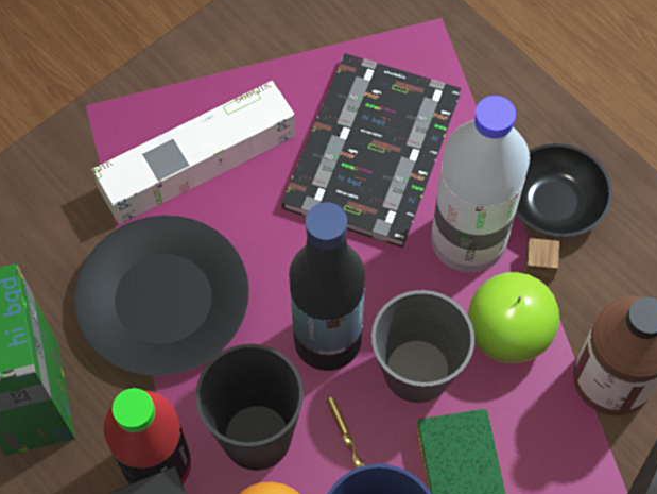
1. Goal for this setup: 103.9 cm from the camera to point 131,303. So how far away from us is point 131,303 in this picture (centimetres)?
approx. 116.9 cm
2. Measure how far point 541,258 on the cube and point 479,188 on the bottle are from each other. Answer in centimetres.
approx. 14.6 cm
